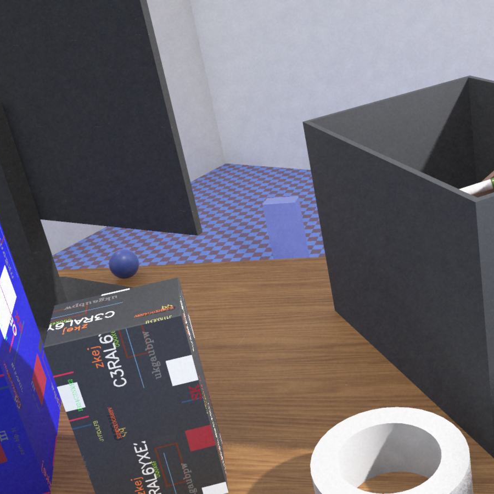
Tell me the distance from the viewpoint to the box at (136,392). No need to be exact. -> Approximately 57 cm.
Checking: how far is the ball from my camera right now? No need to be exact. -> The depth is 101 cm.
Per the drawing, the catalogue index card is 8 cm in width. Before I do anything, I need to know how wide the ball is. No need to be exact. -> It measures about 4 cm.
